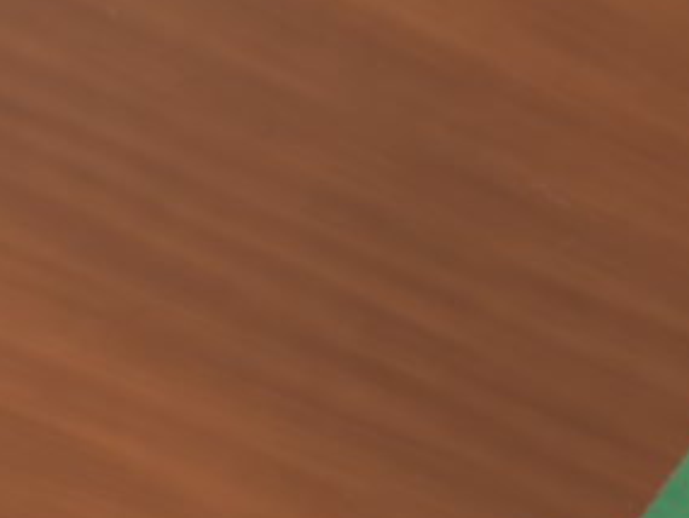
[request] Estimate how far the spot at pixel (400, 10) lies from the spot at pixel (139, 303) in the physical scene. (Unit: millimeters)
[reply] 79
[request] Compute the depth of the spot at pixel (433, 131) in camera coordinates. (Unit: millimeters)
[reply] 196
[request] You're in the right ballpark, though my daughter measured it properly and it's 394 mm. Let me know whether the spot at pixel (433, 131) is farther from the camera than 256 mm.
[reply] Yes
